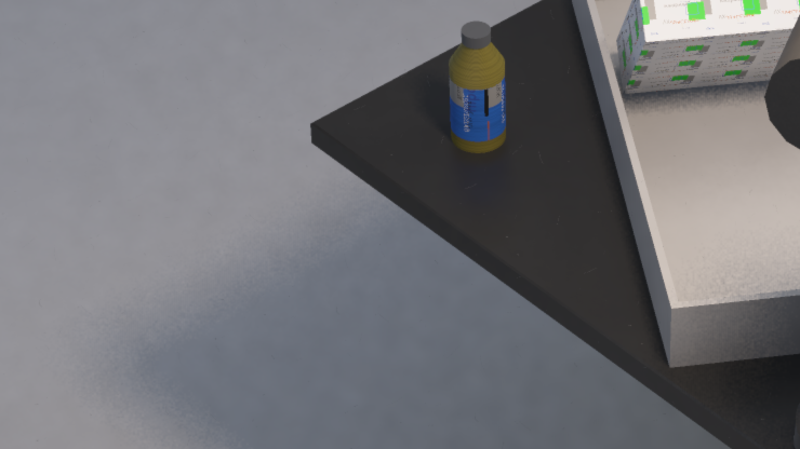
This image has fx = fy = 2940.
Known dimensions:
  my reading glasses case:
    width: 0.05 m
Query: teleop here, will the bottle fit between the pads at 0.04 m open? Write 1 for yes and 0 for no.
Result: 0
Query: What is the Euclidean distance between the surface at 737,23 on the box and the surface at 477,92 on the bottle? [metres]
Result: 0.28 m
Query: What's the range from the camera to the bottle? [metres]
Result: 2.99 m
